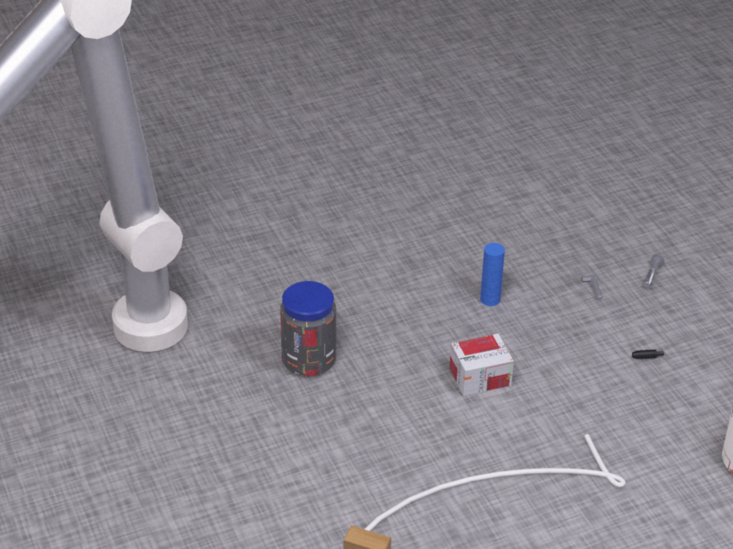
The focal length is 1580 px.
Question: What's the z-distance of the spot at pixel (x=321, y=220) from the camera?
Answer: 2.3 m.

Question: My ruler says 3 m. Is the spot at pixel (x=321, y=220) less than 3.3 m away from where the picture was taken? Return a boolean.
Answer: True

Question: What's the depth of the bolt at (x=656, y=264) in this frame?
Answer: 2.9 m.

